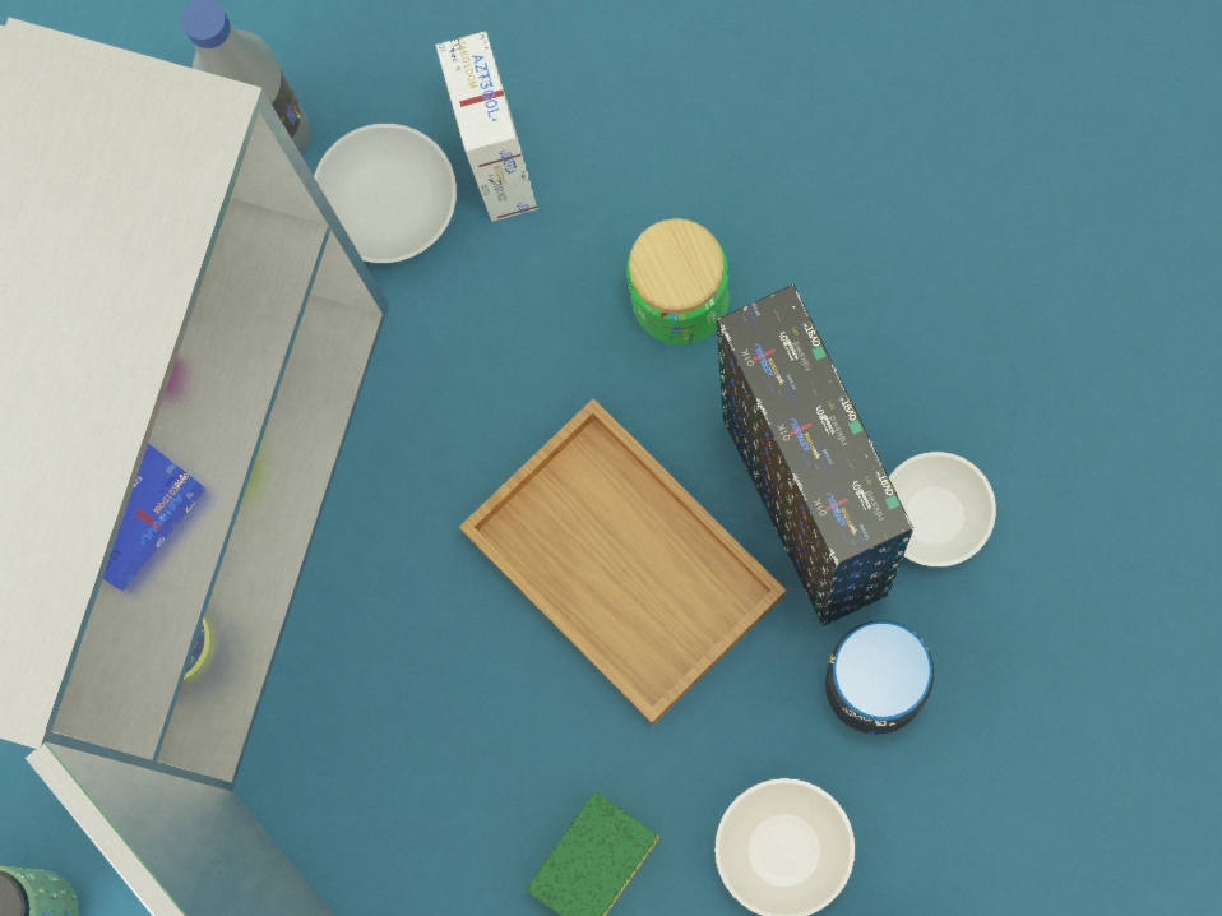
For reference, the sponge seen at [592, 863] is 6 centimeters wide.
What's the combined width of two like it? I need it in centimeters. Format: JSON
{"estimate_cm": 12}

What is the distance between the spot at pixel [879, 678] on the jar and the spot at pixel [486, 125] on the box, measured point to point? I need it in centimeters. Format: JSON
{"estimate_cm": 50}

